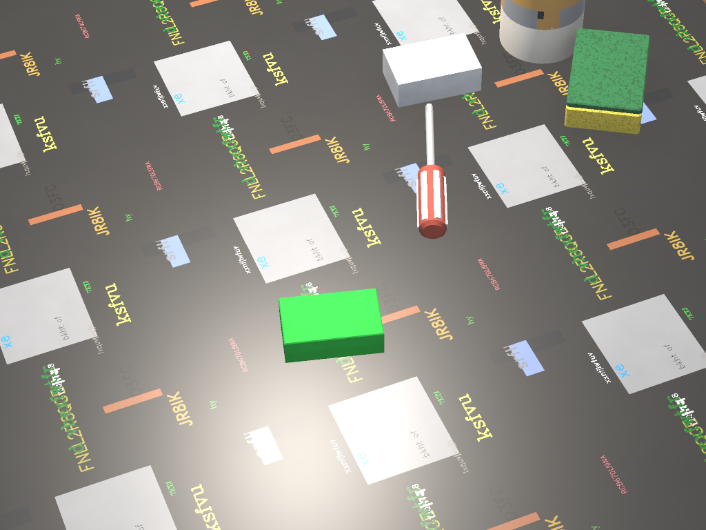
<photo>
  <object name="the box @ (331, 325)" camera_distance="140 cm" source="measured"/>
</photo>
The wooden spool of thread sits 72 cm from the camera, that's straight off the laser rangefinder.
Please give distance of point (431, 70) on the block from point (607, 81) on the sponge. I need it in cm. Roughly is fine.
15 cm
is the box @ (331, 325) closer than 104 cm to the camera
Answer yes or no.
no
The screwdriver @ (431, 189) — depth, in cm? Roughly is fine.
150 cm
